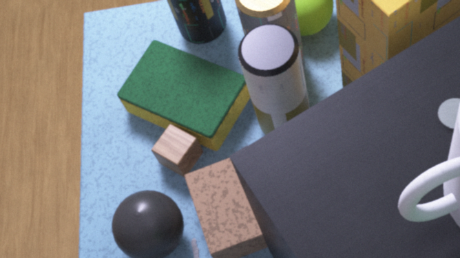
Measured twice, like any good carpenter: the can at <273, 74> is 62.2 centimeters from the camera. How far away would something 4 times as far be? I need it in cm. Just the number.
248.8
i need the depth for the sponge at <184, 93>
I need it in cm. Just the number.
73.9
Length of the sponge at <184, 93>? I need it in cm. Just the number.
11.9
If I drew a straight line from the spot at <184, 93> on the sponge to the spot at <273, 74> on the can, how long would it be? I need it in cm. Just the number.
14.5
